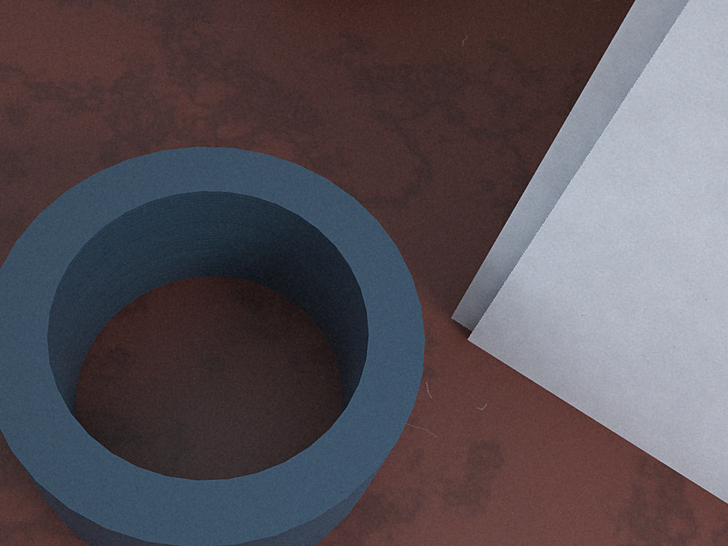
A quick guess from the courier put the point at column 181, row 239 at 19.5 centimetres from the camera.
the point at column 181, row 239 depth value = 24.2 centimetres
